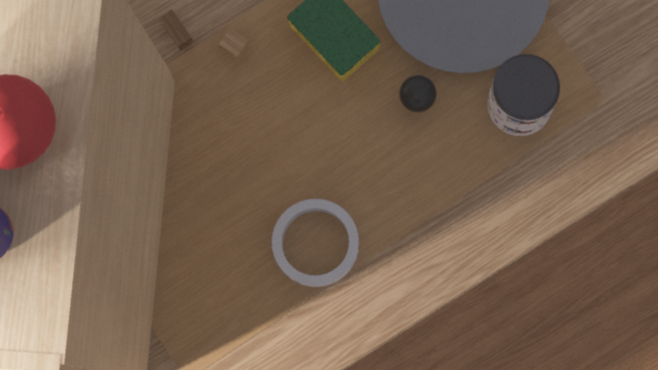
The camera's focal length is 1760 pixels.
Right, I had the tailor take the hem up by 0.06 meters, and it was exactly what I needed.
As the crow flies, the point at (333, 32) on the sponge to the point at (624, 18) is 0.34 meters.
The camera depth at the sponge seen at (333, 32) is 2 meters.
